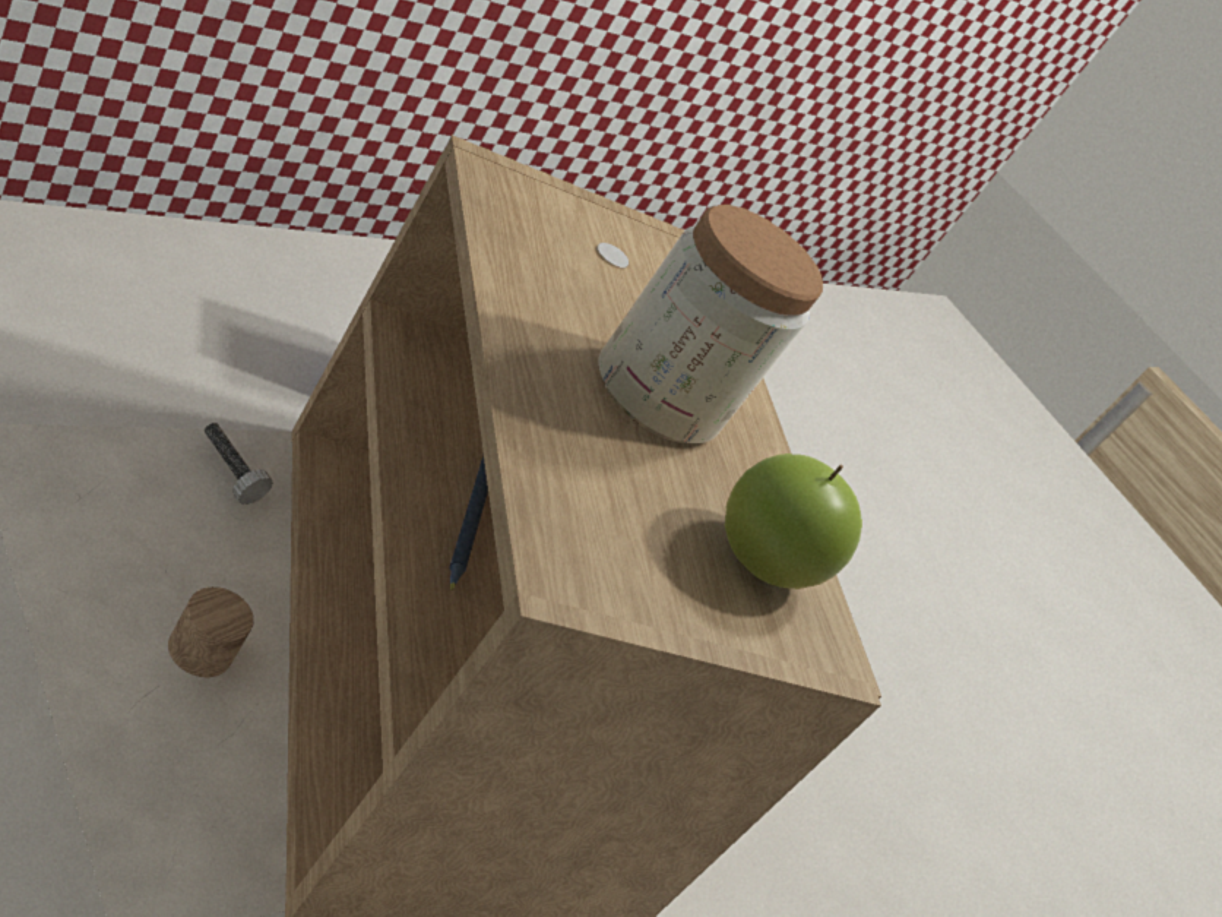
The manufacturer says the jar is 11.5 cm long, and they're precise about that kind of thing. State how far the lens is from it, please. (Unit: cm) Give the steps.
Real size = 11.5 cm (as stated)
Edges: (633, 418), (782, 230)
Size in pixels = sqrt((782 - 633)**2 + (418 - 230)**2) = 240 px
Focal length ~ 1350 px
Distance = focal length * real size / size in pixels = 1350 * 11.5 / 240 = 64.7 cm
